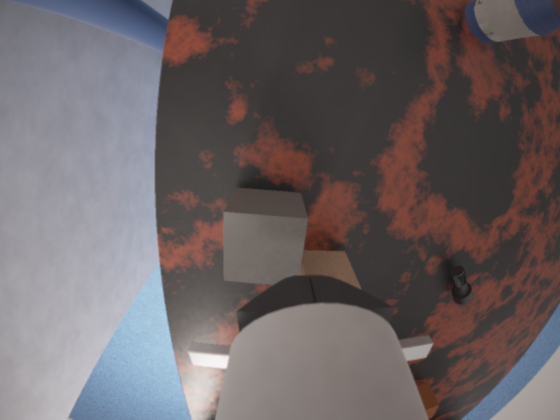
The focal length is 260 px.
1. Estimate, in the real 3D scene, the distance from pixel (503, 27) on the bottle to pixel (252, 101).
Just about 0.216 meters.
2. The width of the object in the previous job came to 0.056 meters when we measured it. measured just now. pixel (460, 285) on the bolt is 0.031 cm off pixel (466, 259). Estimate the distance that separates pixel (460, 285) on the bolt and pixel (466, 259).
It looks closer to 0.031 meters, so I'd double-check that 0.031 cm.
